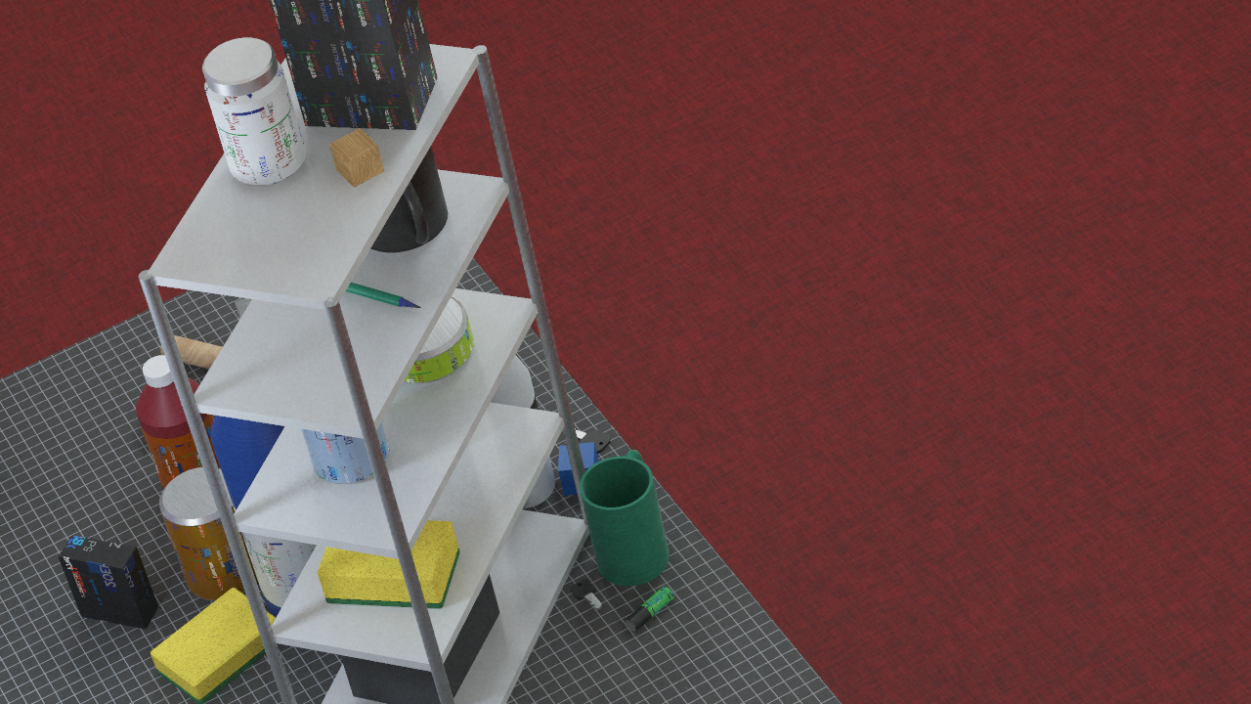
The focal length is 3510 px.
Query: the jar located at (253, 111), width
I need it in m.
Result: 0.06 m.
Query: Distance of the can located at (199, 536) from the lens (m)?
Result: 3.19 m.
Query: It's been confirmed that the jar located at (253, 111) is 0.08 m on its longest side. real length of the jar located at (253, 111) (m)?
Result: 0.08 m.
